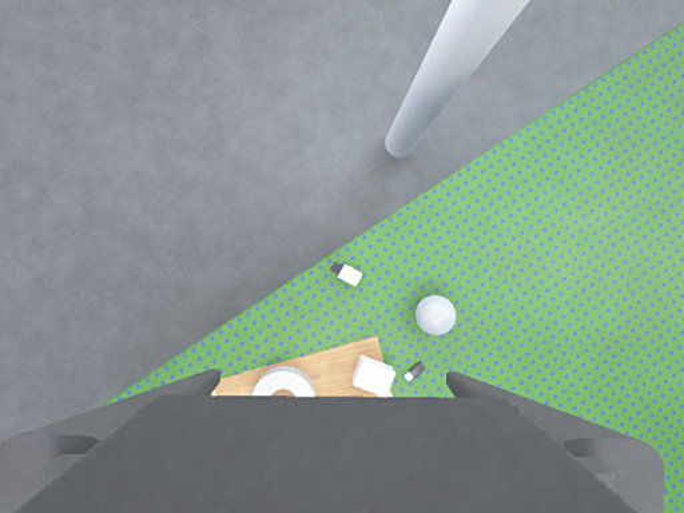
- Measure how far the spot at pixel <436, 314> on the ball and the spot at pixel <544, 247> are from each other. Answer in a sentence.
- The spot at pixel <436, 314> on the ball and the spot at pixel <544, 247> are 6.5 inches apart.
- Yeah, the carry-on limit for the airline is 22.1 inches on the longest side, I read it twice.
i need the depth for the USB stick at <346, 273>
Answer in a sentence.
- Measured from the camera, the USB stick at <346, 273> is 15 inches away.
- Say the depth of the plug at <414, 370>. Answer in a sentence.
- The depth of the plug at <414, 370> is 15.2 inches.
